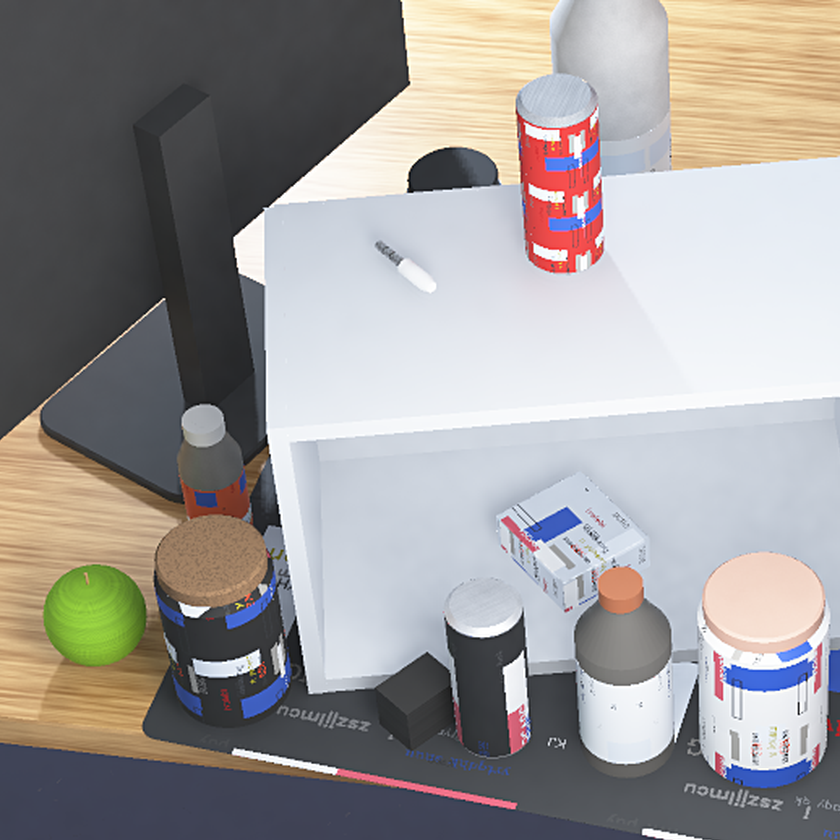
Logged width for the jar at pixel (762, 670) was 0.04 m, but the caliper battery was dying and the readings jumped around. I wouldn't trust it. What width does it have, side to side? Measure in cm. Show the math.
Distance from the camera: about 209.0 cm
Edges: (699, 669), (827, 669)
Span in the image = 827 - 699 = 128 px
Focal length: about 3180 px
Real span = distance from the camera * span in the image / focal length = 209.0 * 128 / 3180 = 8.4 cm
